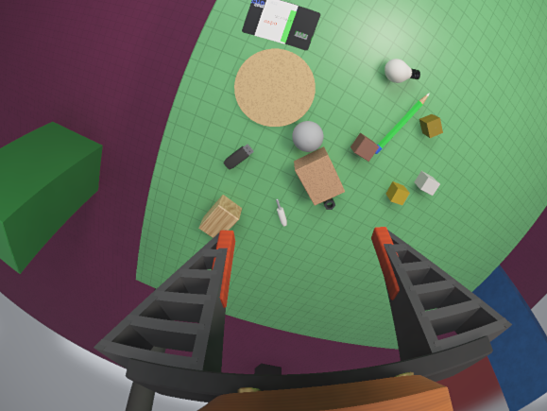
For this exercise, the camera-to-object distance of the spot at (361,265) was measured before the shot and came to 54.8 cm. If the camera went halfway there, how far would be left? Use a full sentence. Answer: Going by the figure you gave, it's 27.4 cm.
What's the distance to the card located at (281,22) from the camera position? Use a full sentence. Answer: Relative to the camera, the card located at (281,22) sits at a depth of 30.3 cm.
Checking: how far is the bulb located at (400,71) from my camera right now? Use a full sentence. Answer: The camera depth at the bulb located at (400,71) is 29.9 cm.
